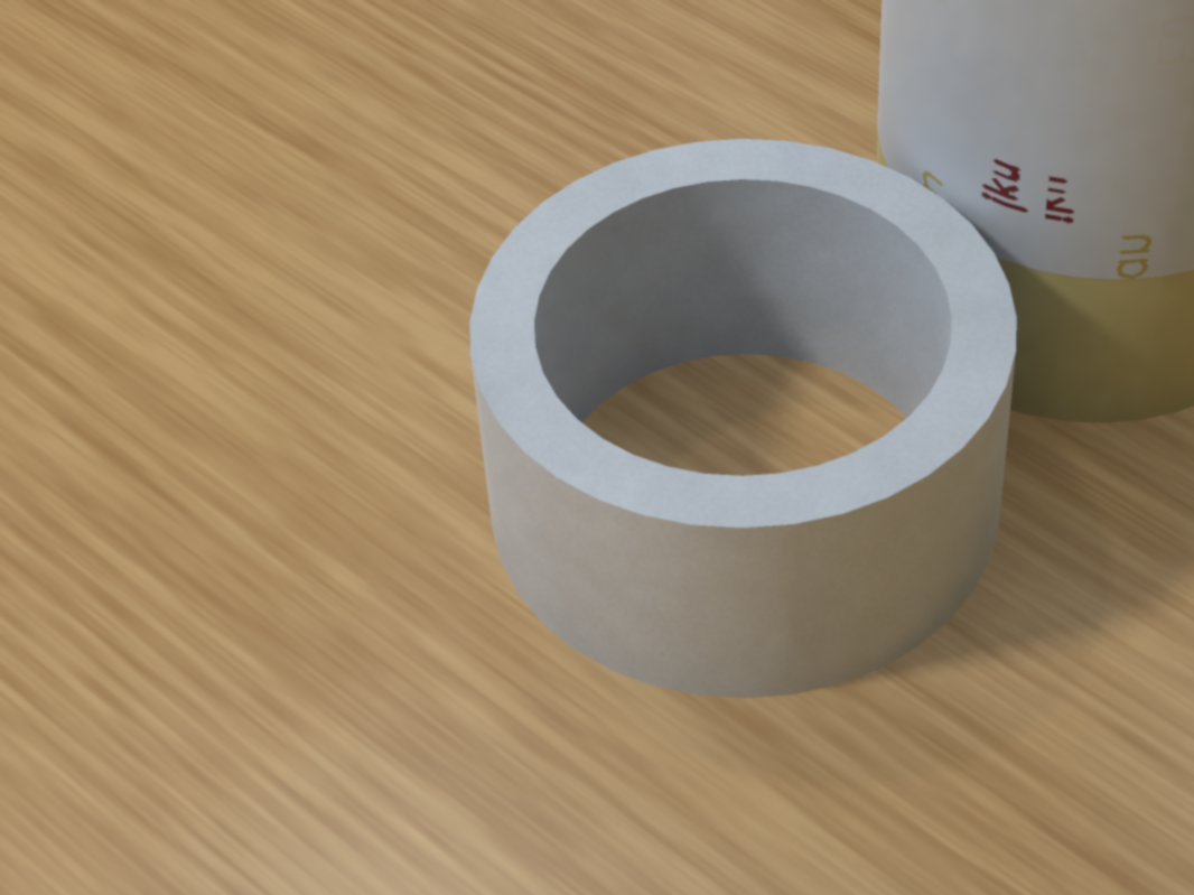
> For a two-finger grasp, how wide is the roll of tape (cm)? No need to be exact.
9 cm
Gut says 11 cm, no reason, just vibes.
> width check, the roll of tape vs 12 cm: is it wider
no
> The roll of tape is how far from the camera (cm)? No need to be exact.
52 cm
